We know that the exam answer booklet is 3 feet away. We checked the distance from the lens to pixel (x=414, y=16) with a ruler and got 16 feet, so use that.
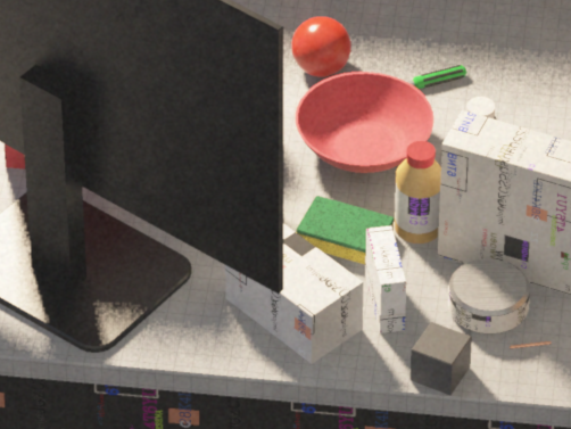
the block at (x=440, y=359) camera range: 14 feet
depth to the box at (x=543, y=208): 15 feet
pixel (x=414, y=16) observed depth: 16 feet
